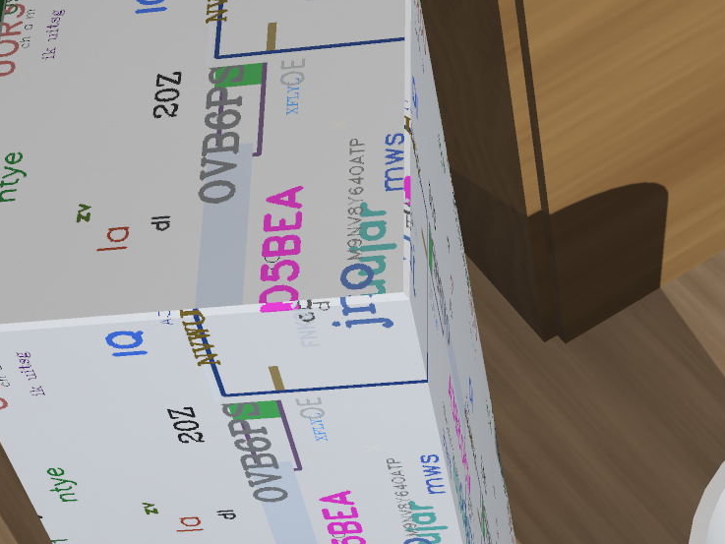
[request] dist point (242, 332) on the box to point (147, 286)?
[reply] 15 millimetres
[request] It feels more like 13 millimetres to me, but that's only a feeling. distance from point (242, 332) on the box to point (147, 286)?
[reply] 15 millimetres
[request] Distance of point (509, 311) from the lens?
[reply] 522 millimetres
